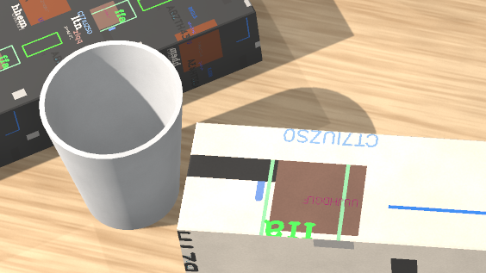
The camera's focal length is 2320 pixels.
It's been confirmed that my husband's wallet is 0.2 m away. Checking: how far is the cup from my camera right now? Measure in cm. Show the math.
Actual size ≈ 11.4 cm
Opposite edges: (110, 40), (110, 226)
Apparent size = 226 − 40 = 186 px
Depth = focal length × actual size / apparent size = 2320 × 11.4 / 186 = 142.2 cm
